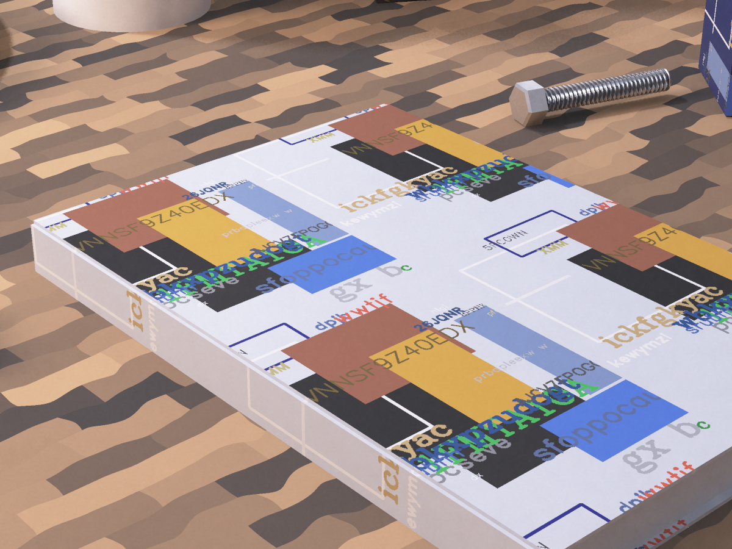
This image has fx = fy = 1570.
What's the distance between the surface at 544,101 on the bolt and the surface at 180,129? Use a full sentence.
Taking depth into account, the surface at 544,101 on the bolt and the surface at 180,129 are 11.6 cm apart.
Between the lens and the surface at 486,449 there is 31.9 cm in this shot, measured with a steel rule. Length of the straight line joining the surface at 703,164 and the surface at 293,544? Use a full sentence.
The vector from the surface at 703,164 to the surface at 293,544 has a length of 22 cm.
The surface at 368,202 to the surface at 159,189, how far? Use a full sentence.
The segment joining the surface at 368,202 and the surface at 159,189 has a length of 5.7 cm.
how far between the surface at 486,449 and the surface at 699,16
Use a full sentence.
A straight line from the surface at 486,449 to the surface at 699,16 would be 32.6 cm long.
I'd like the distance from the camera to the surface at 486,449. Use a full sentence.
The distance between the lens and the surface at 486,449 is 31.9 cm.
